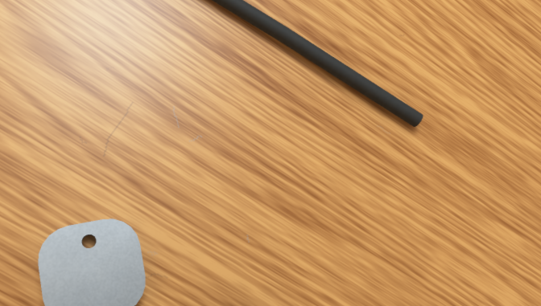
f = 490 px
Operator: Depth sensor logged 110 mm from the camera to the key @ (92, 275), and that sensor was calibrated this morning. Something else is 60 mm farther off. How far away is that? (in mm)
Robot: 170
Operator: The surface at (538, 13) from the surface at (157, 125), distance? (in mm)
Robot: 144
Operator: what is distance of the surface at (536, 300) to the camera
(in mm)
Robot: 151
